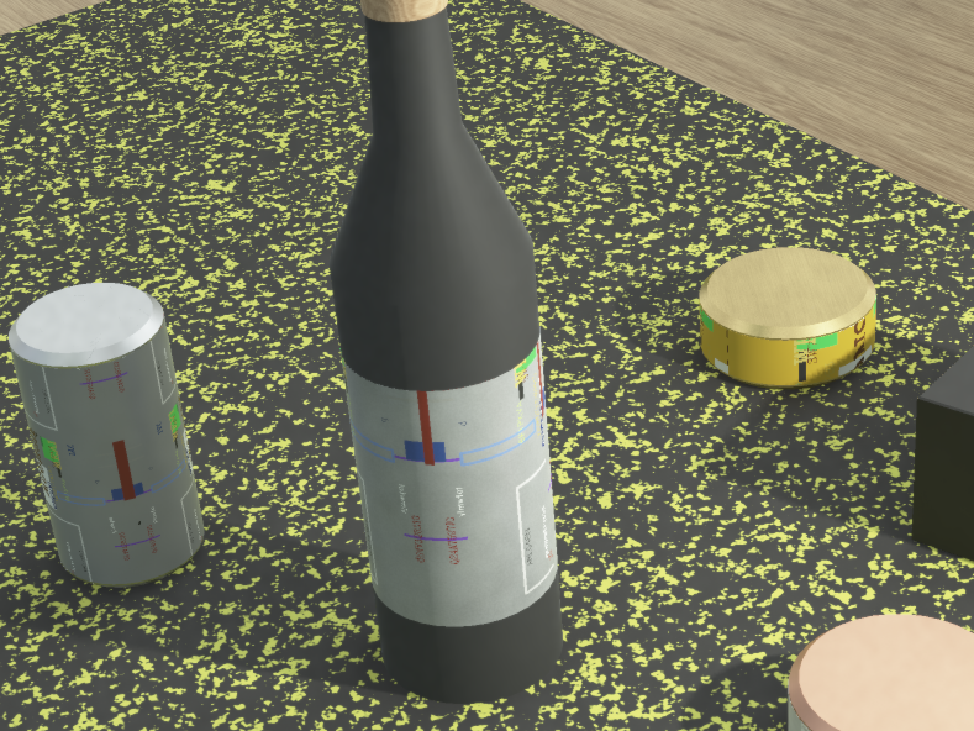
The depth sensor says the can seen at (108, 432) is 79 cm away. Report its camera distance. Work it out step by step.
Distance from the camera ≈ 79.0 cm, as given
No estimate is needed, so the answer is 79.0 cm.
